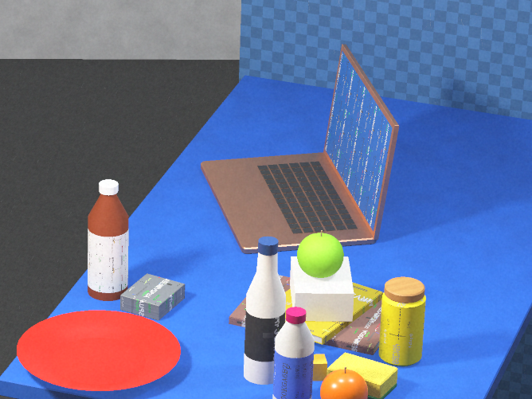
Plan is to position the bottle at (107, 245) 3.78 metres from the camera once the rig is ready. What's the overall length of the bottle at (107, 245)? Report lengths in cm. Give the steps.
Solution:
Distance ≈ 450.3 cm
Edges: (108, 179), (108, 300)
Apparent size = 300 − 179 = 121 px
Focal length ≈ 2830 px
Actual size = distance × apparent size / focal length = 450.3 × 121 / 2830 = 19.3 cm
